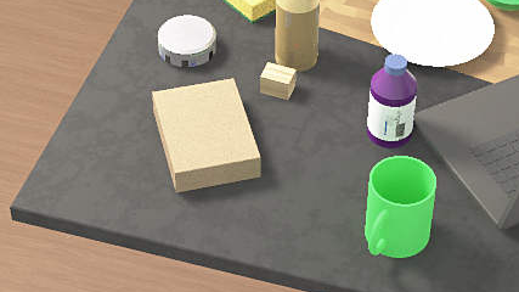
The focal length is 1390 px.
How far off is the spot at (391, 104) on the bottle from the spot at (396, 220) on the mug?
Going straight from the spot at (396, 220) on the mug to the spot at (391, 104) on the bottle covers 20 centimeters.
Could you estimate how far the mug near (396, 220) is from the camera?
The camera is separated from the mug near (396, 220) by 175 centimeters.
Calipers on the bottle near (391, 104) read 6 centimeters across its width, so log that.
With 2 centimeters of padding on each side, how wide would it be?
That comes to 10 centimeters.
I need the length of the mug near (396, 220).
The longest visible dimension of the mug near (396, 220) is 13 centimeters.
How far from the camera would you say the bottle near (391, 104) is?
The bottle near (391, 104) is at a depth of 179 centimeters.
